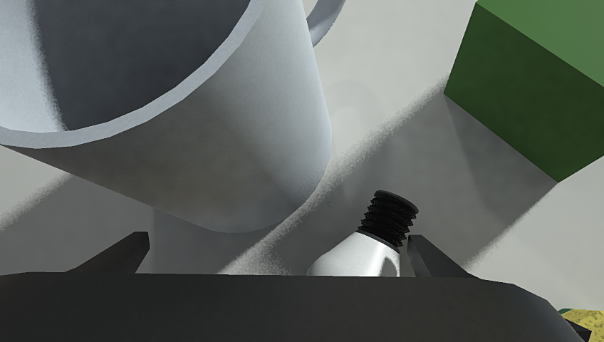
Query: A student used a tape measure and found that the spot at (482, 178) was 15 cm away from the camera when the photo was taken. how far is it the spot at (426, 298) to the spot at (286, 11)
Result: about 5.9 cm
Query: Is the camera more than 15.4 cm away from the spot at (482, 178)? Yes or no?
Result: no
